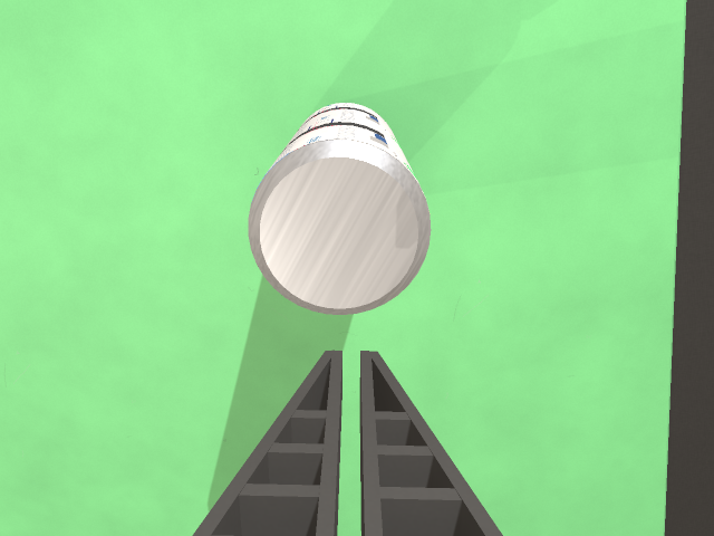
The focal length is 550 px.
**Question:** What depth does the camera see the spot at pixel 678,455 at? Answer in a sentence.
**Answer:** It's about 122.9 cm away.

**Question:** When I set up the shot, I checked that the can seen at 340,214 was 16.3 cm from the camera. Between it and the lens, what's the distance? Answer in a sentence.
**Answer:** The answer is 16.3 cm.

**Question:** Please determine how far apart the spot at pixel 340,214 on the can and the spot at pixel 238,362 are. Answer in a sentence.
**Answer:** I get 20.9 cm.

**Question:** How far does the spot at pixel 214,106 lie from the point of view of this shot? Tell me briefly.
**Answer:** 28.9 cm from the camera.

